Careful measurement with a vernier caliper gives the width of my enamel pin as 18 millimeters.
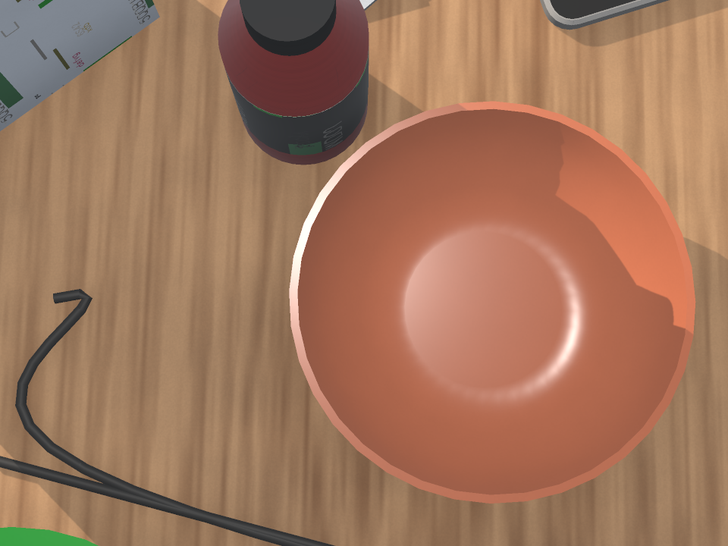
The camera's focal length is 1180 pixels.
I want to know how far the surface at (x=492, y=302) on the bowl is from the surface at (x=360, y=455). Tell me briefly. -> It comes to 78 millimeters.
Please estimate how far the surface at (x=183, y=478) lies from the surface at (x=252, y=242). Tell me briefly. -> Estimated: 95 millimeters.
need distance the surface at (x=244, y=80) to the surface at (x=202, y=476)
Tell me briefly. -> I'd say 154 millimeters.
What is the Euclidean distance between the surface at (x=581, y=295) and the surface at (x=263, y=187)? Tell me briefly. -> That's roughly 132 millimeters.
